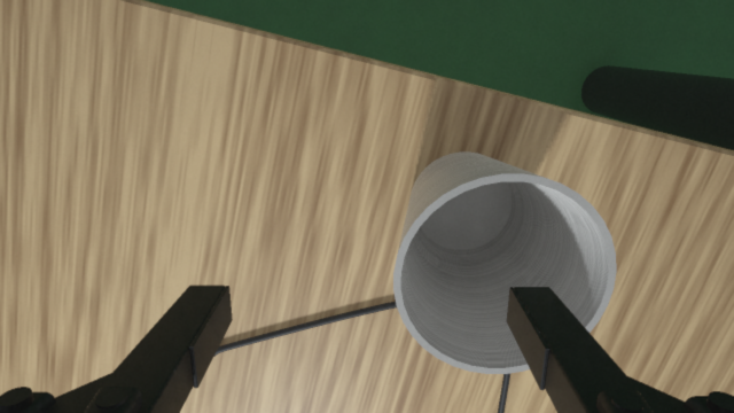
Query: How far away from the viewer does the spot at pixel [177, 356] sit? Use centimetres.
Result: About 9.3 centimeters.
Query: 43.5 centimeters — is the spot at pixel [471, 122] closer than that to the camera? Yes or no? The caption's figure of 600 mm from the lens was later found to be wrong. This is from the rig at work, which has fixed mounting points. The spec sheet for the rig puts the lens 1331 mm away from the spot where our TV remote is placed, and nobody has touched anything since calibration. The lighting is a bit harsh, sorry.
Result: Yes.
